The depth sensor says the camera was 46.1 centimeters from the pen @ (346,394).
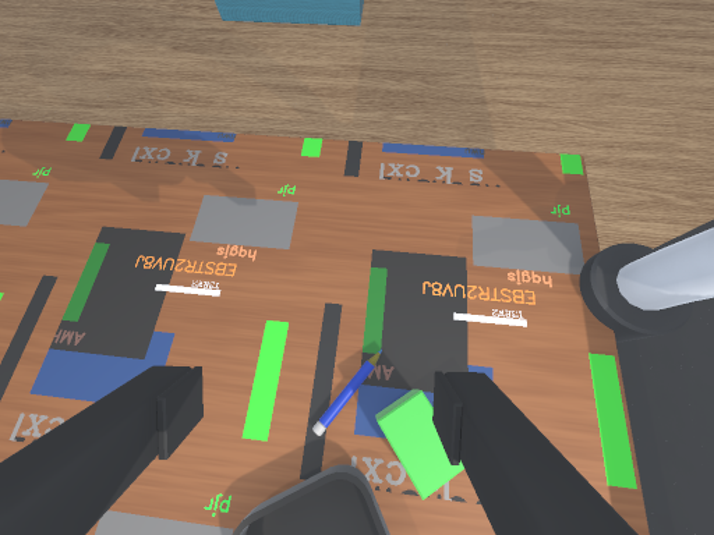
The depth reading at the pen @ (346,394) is 46.1 centimeters.
